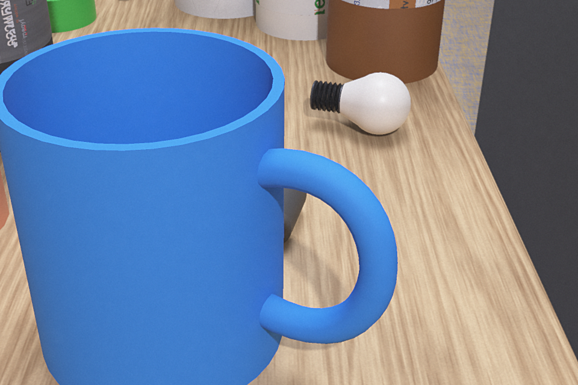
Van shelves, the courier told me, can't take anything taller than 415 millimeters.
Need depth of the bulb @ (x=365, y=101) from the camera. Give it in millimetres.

351 millimeters

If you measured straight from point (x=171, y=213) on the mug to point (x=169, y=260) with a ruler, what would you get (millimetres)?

14 millimeters

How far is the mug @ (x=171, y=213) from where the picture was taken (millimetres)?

192 millimeters

